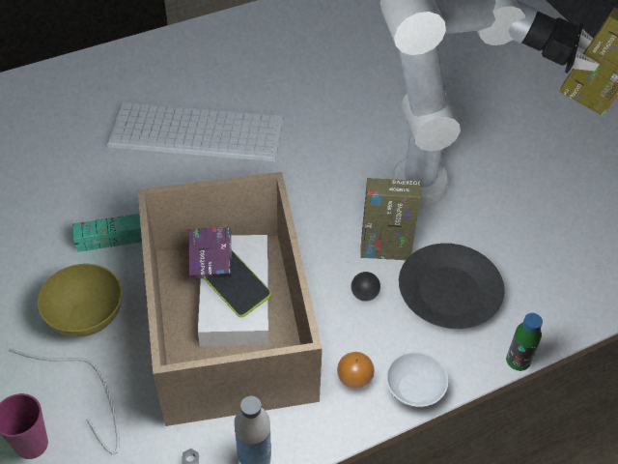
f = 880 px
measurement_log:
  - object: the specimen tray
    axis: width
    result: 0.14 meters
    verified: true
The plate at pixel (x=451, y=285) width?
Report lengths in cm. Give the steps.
Distance ≈ 162.5 cm
Edges: (399, 285), (503, 285)
Size in pixels = 503 − 399 = 104 px
Actual size = distance × size in pixels ÷ focal length = 162.5 × 104 ÷ 880 = 19.2 cm
